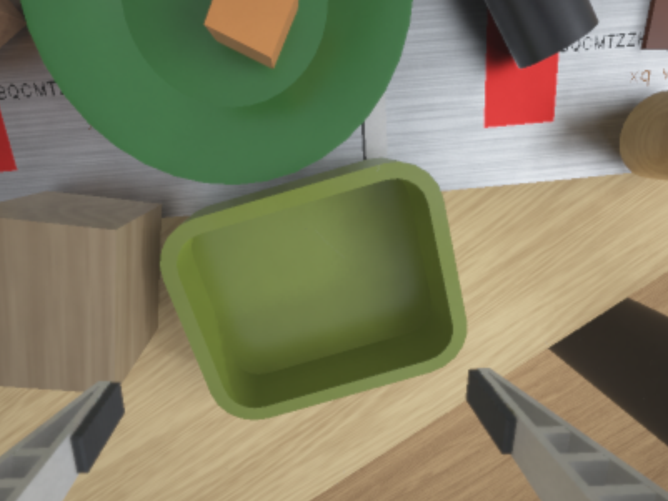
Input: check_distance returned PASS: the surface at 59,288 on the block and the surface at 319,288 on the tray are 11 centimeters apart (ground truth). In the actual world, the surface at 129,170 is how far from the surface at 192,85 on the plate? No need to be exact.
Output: 5 centimeters.
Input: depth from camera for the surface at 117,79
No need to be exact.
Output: 15 centimeters.
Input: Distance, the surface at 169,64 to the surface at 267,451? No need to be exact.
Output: 21 centimeters.
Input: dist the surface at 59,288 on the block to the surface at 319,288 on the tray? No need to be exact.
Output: 11 centimeters.
